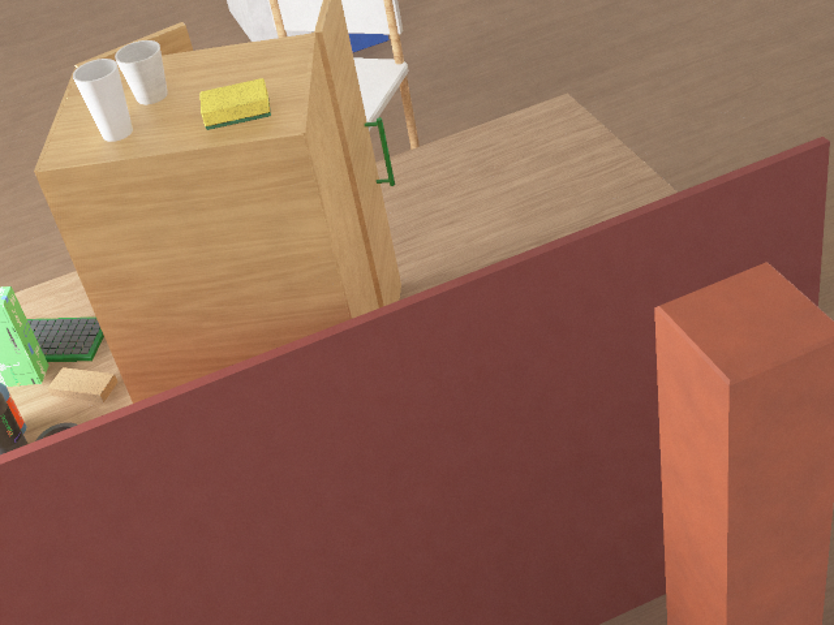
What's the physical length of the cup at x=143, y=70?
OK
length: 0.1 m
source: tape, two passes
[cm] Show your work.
Actual size = 10.0 cm (as stated)
Answer: 10.0 cm
